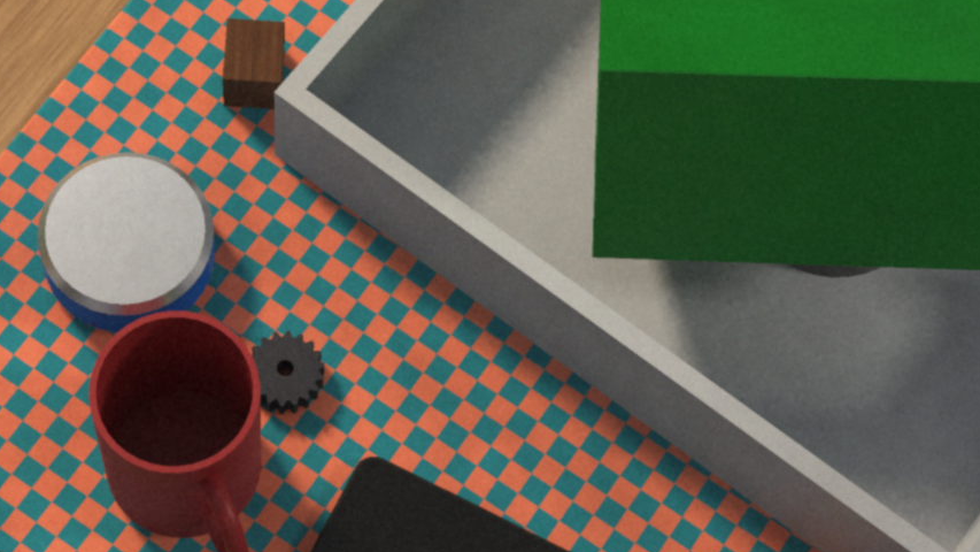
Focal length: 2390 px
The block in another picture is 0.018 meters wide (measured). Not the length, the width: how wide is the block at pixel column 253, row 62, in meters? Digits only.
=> 0.029
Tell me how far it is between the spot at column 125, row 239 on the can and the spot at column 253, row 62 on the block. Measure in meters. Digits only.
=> 0.114
